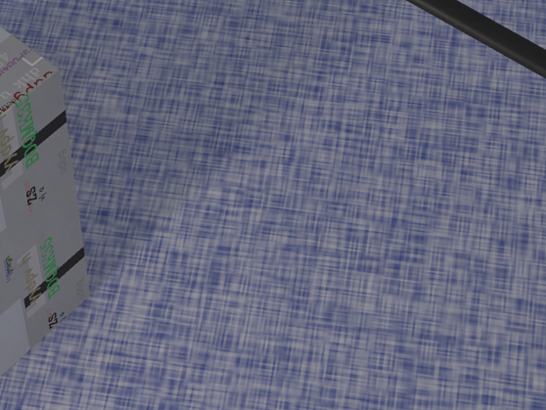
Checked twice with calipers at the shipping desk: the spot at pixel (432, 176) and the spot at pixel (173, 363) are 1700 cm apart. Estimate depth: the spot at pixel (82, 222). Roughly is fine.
106 cm
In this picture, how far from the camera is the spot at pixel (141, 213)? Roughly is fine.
106 cm
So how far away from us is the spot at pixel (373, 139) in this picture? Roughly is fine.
110 cm
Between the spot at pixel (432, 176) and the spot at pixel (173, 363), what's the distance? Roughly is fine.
I think there's been a mix-up: it looks like 21 cm, not 1700 cm.
